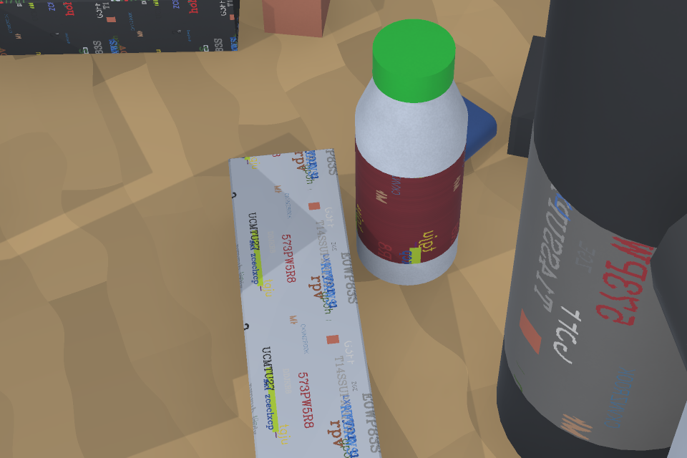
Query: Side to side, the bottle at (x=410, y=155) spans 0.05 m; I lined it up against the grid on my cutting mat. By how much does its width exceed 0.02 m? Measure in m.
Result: It works out to 0.03 m.
